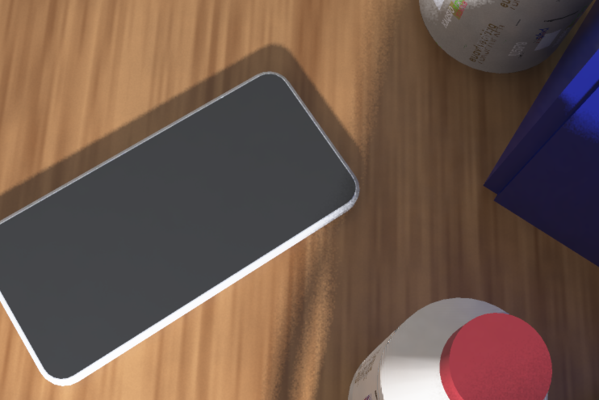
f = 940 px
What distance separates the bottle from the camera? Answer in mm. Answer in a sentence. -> The depth at the bottle is 270 mm.
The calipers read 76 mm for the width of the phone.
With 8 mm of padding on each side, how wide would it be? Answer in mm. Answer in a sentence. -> Going by the figure you gave, it's 92 mm.
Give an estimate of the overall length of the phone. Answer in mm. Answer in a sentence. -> The true length of the phone, not its pixel size, is 157 mm.
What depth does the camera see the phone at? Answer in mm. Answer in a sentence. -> The depth of the phone is 408 mm.
